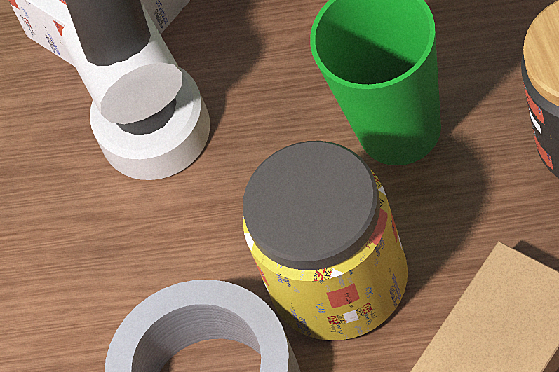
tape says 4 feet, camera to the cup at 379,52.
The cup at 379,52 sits 4 feet from the camera.
